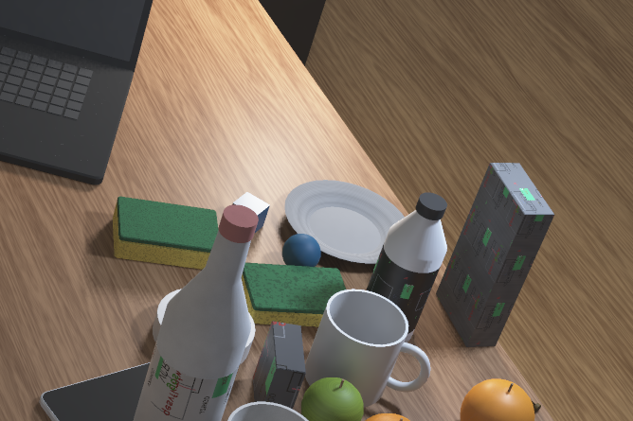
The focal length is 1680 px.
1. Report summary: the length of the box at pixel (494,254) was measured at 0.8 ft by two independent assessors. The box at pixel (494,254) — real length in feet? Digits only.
0.8
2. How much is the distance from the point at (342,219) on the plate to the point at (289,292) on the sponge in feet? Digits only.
0.8
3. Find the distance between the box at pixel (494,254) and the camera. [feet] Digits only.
7.3
